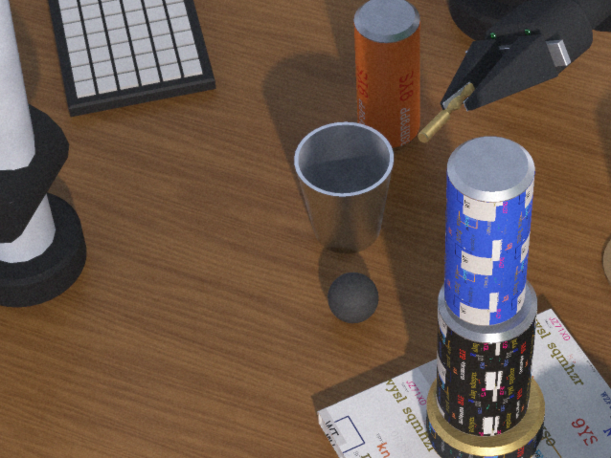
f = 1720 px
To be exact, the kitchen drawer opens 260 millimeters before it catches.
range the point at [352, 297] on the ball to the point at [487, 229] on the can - 288 millimeters
